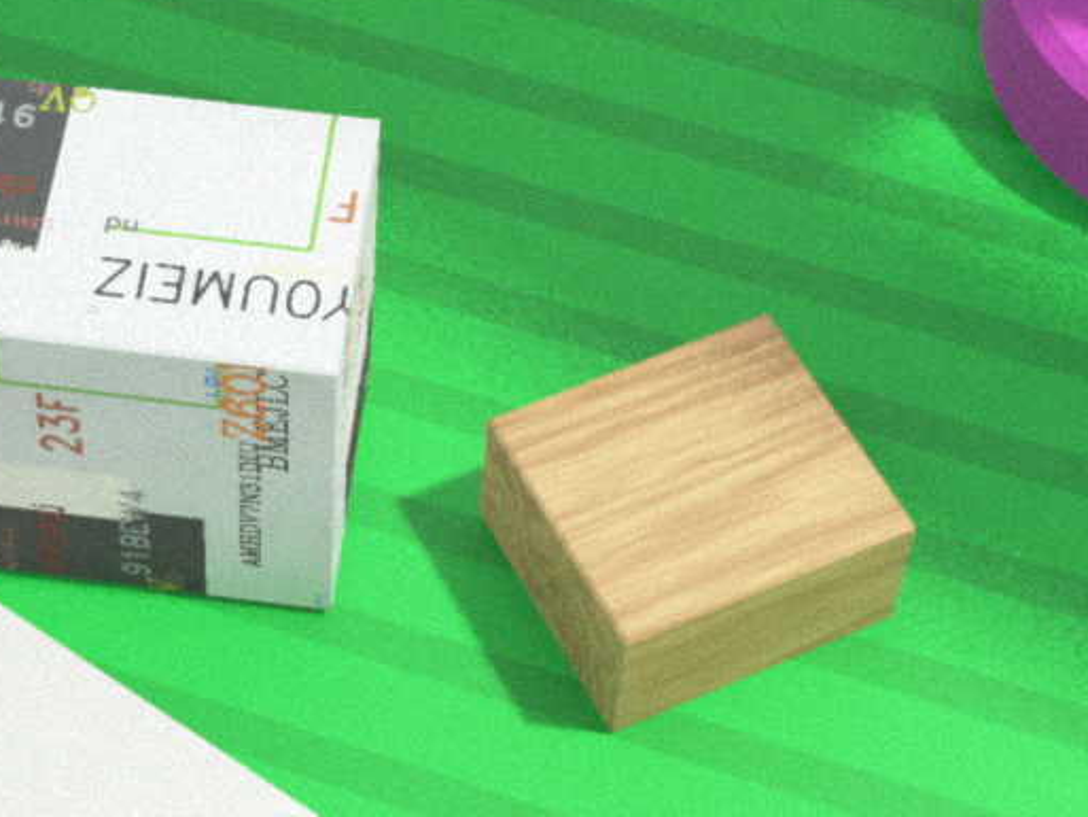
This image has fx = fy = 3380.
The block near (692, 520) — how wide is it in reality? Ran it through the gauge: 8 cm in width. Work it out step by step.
Physical size = 8.0 cm (from the question)
No estimate is needed, so the answer is 8.0 cm.
